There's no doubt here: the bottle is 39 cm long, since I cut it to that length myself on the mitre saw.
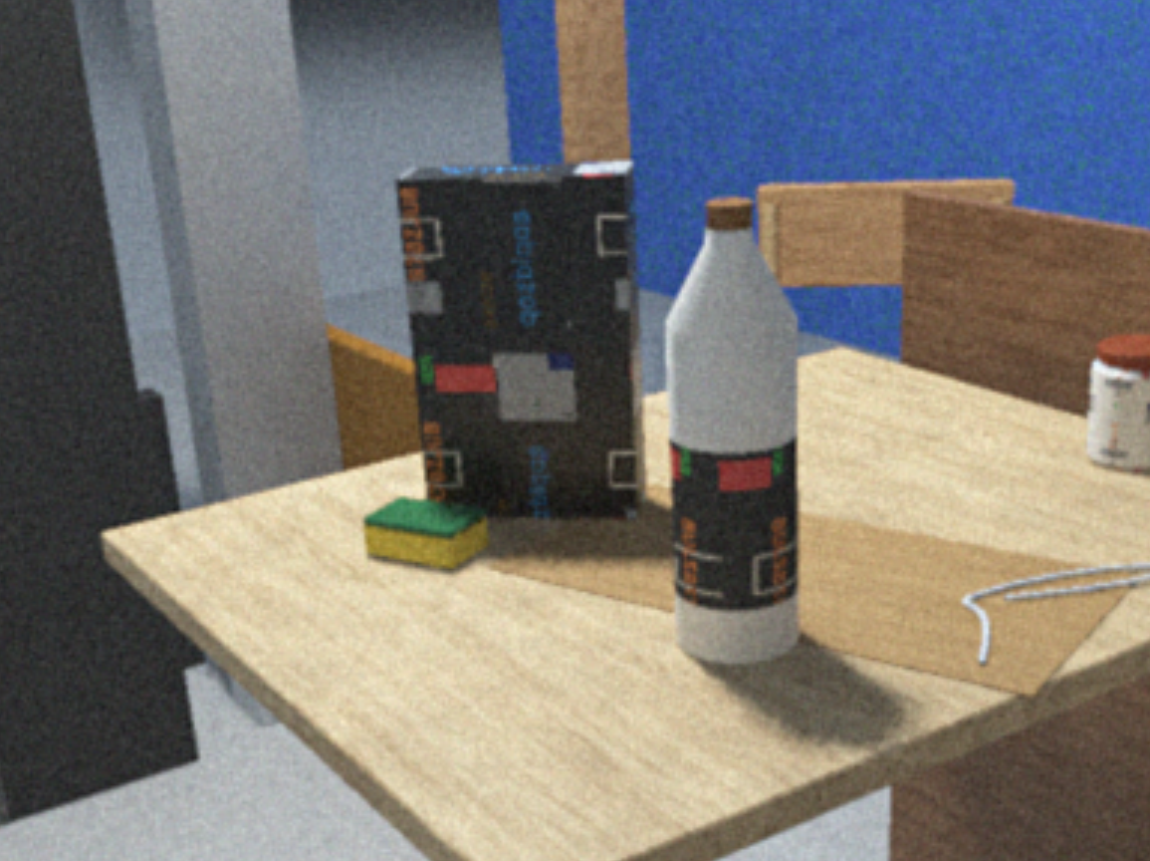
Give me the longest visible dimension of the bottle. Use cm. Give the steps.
True span = 39.0 cm (as stated)
No estimate is needed, so the answer is 39.0 cm.
